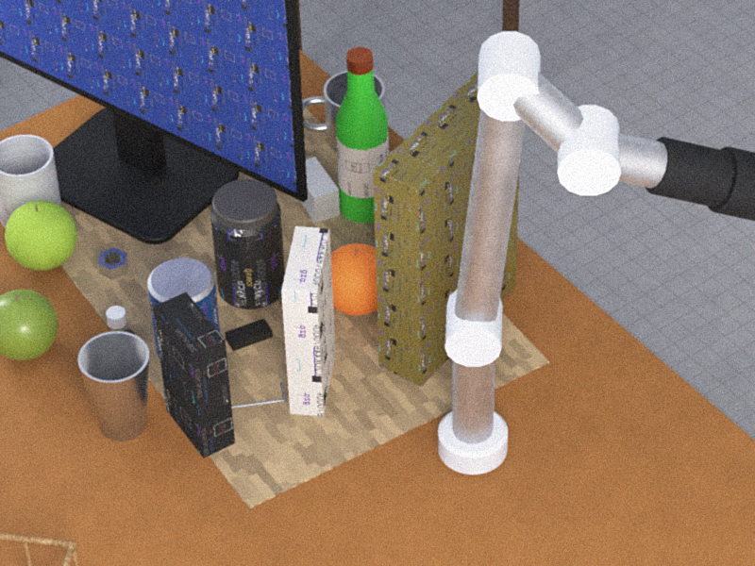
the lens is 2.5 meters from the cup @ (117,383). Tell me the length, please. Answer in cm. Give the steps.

Depth ≈ 250.0 cm (from the question)
Endpoints: (113, 331), (113, 440)
Size in the image = 440 - 331 = 109 px
Focal length ≈ 2330 px
Physical size = depth * size in the image / focal length = 250.0 * 109 / 2330 = 11.7 cm
